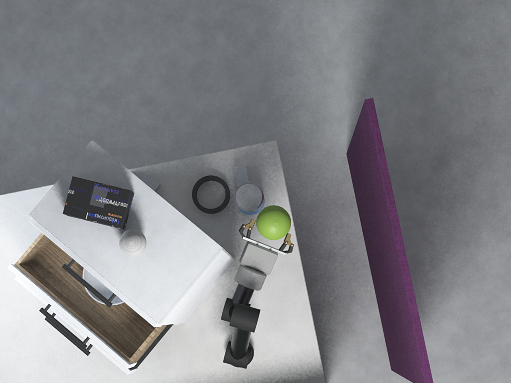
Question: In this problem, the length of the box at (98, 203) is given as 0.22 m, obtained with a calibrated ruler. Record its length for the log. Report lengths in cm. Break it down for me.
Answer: Actual span = 22.0 cm (as stated)
Answer: 22.0 cm
